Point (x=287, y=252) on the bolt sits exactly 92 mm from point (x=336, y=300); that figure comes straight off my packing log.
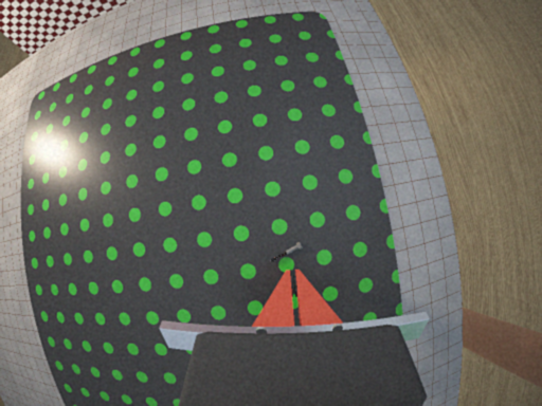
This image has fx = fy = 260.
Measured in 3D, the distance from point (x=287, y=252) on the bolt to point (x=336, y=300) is 92 mm.
